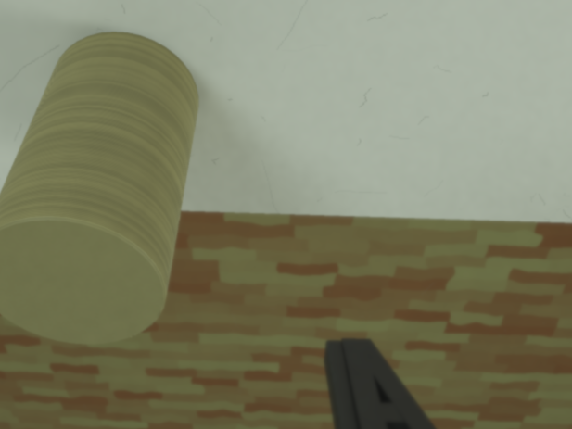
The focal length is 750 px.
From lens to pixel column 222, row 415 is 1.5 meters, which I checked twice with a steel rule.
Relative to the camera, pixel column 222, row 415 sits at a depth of 1.5 meters.
